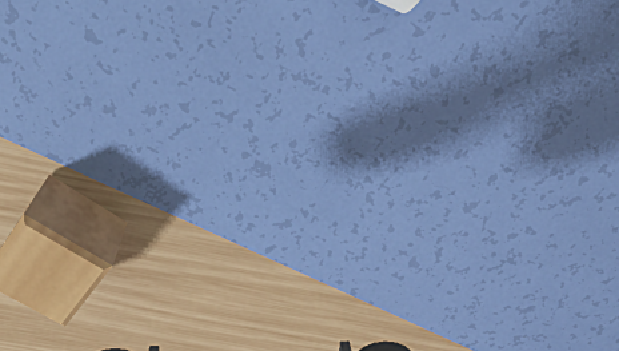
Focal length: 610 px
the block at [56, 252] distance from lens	11.7 cm
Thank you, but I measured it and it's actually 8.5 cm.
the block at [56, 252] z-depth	8.5 cm
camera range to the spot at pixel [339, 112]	9.5 cm
